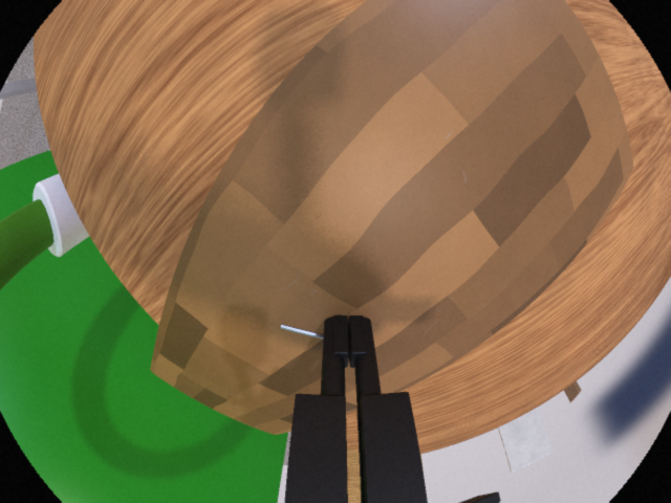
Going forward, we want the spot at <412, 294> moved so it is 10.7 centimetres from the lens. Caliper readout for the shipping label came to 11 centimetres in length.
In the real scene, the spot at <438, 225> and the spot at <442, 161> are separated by 3.4 centimetres, point to point.
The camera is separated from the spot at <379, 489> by 5.2 centimetres.
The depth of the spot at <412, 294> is 13.7 centimetres.
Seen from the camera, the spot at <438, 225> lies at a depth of 11.5 centimetres.
